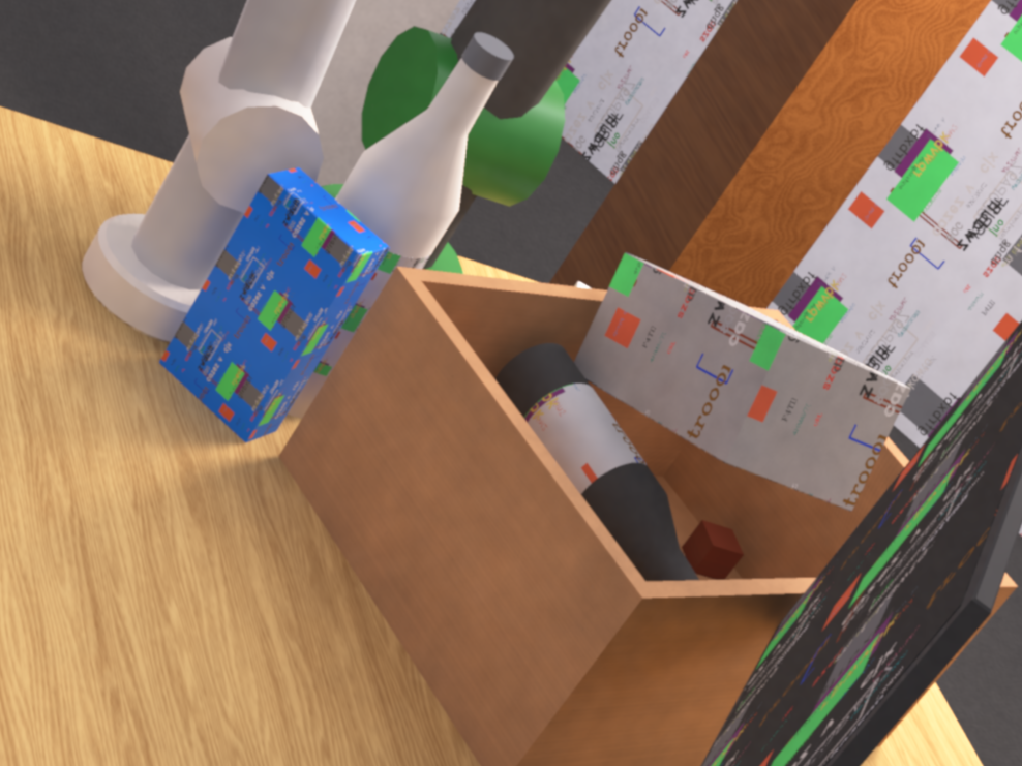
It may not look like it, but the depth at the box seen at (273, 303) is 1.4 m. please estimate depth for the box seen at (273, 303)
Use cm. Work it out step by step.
Depth = 140.0 cm (given)
There's nothing to calculate: the depth is 140.0 cm.
